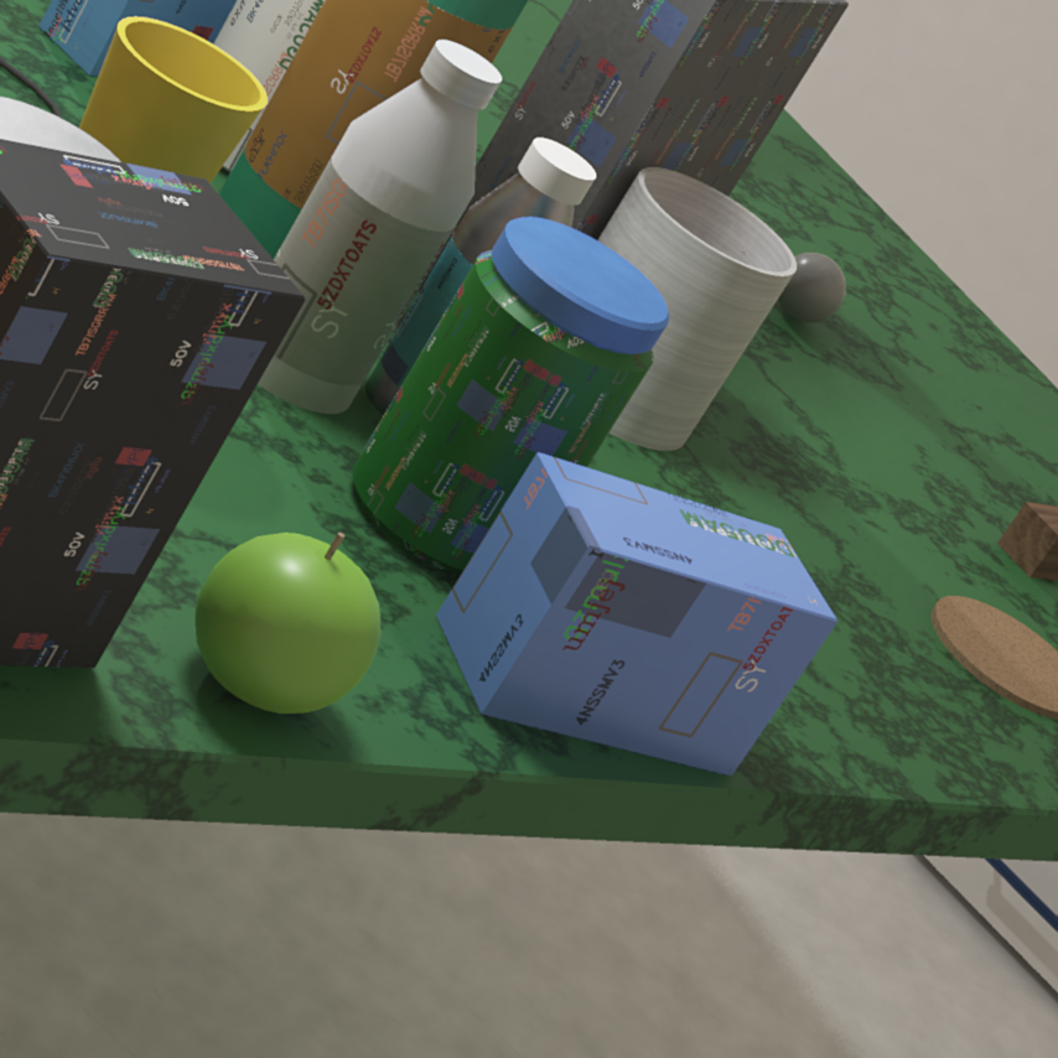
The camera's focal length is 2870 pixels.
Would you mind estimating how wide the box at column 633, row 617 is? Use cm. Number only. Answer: 13.5
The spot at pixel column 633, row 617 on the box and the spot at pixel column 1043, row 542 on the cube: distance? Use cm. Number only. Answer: 47.8
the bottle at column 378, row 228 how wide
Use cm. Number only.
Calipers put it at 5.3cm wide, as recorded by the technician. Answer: 5.3
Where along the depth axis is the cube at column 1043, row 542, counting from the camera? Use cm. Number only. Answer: 141.6
